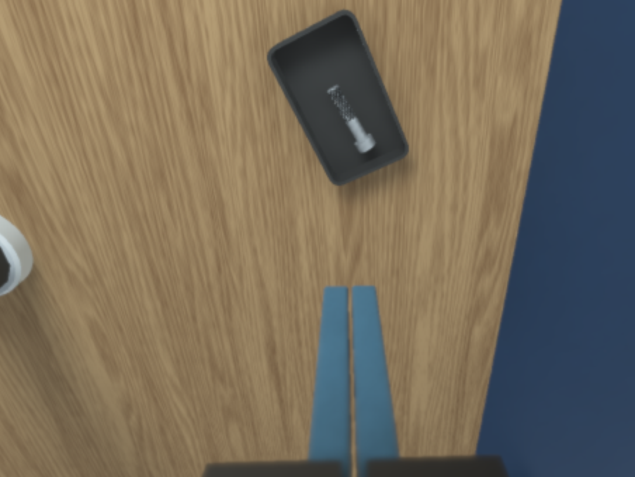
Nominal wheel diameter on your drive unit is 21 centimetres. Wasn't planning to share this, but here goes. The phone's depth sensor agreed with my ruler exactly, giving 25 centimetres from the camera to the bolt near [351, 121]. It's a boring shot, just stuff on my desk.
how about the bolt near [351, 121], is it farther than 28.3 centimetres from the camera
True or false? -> false
